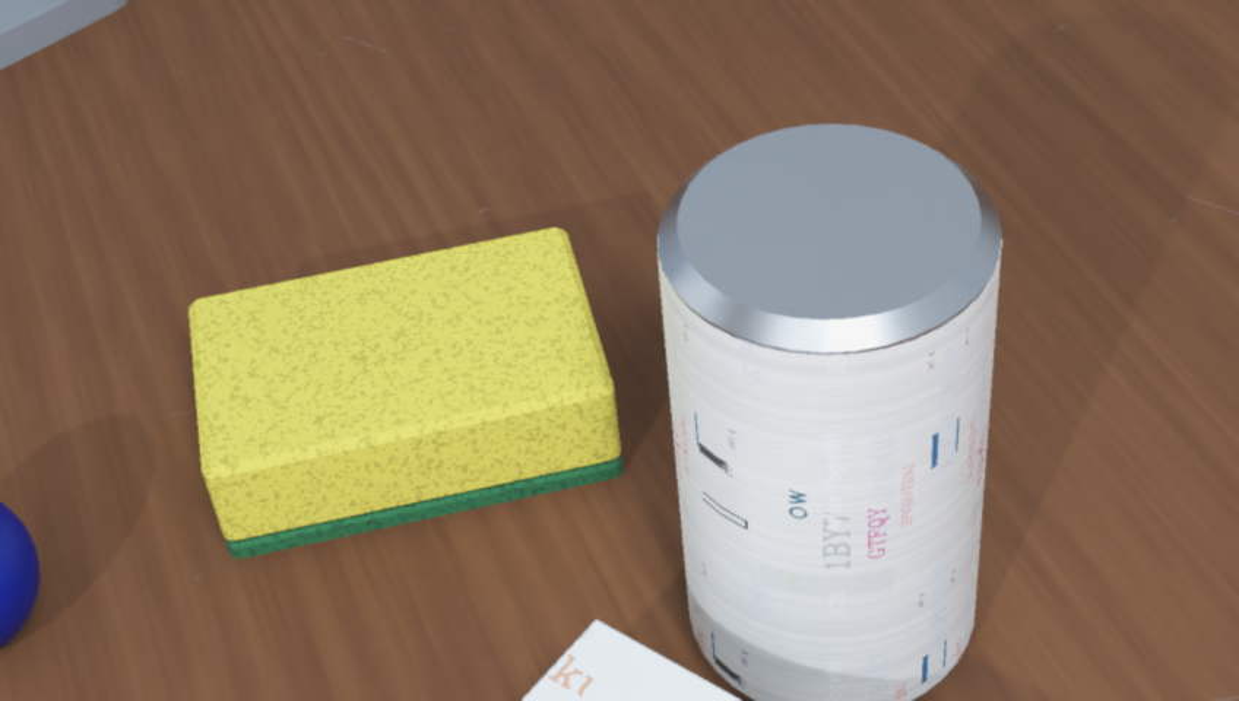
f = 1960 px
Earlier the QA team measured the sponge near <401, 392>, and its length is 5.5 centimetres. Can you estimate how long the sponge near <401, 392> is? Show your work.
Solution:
True size ~ 5.5 cm (as stated)
There's nothing to calculate: the length is 5.5 cm.
